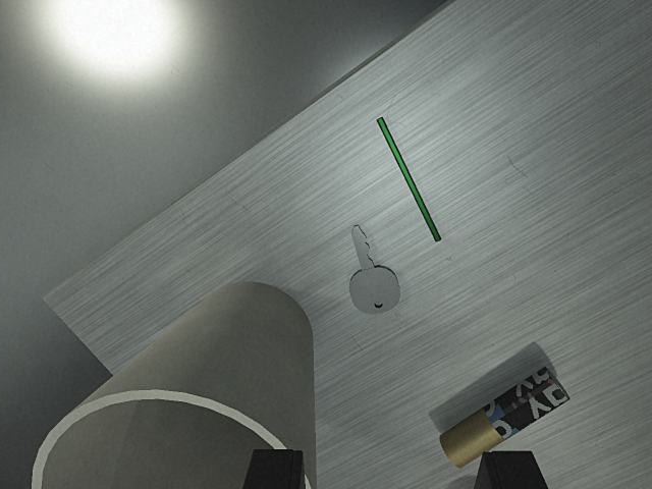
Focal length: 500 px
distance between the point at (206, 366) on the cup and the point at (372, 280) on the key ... 10 cm
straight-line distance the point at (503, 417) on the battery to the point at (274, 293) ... 12 cm
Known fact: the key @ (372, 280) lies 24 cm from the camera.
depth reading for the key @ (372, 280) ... 24 cm
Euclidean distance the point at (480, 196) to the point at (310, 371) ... 11 cm
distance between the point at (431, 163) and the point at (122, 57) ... 83 cm
